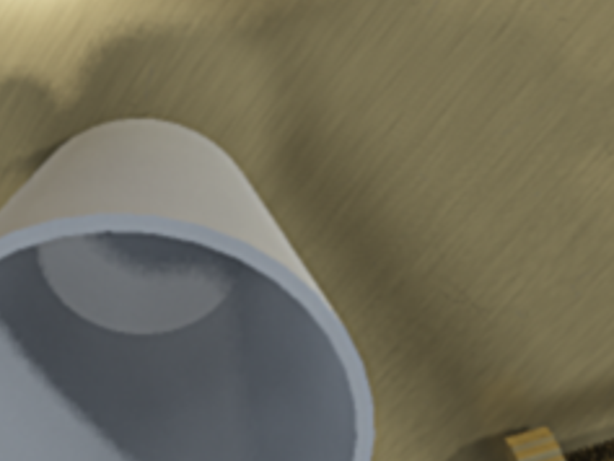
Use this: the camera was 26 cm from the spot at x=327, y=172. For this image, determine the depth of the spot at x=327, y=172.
26 cm

